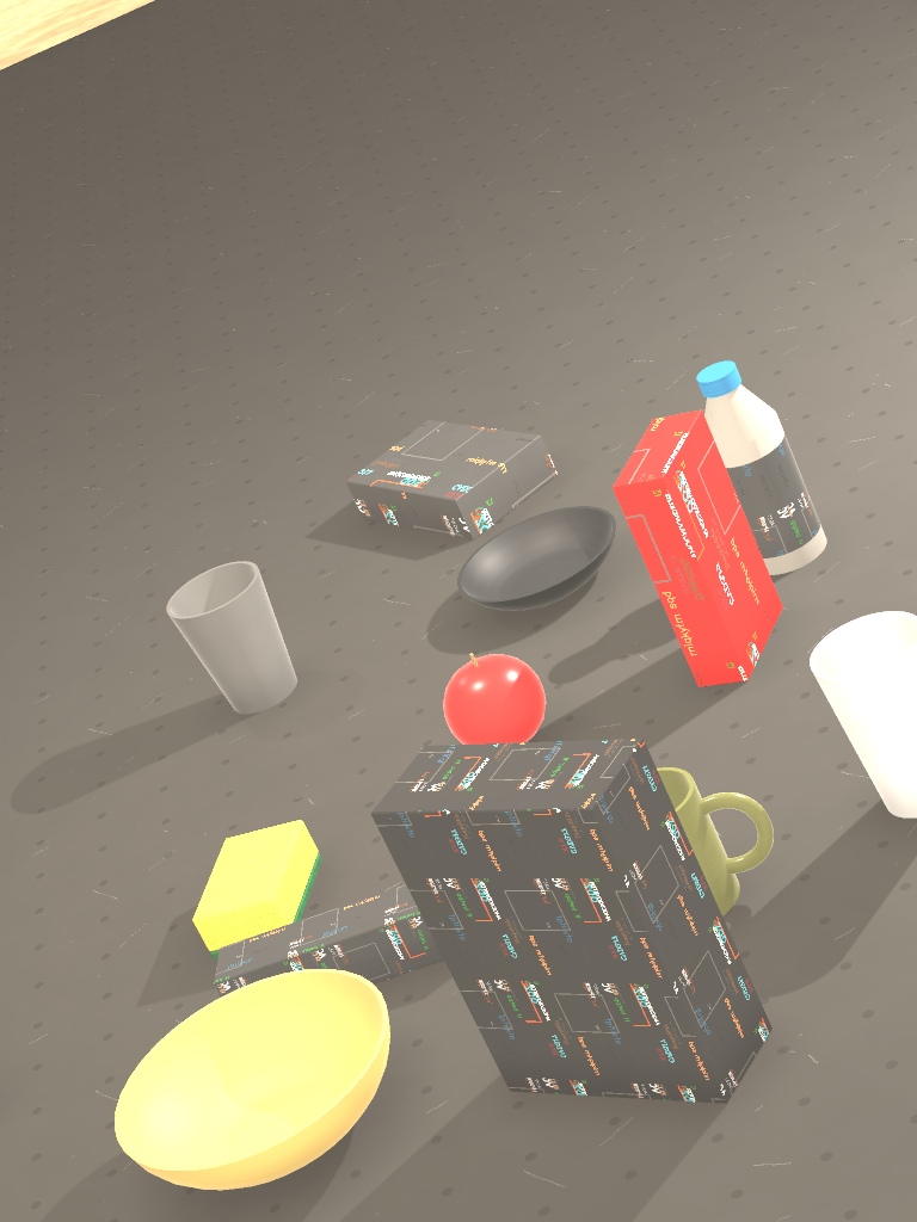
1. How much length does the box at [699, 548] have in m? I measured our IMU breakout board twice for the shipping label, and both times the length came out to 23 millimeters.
0.19 meters
